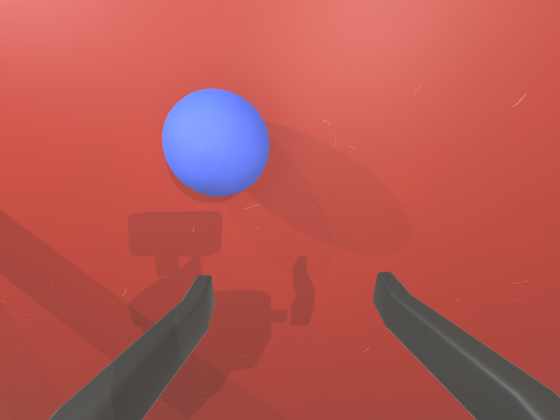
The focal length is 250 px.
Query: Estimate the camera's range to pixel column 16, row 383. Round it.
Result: 32 cm
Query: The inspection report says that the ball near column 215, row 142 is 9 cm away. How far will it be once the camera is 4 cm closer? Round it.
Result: 5 cm
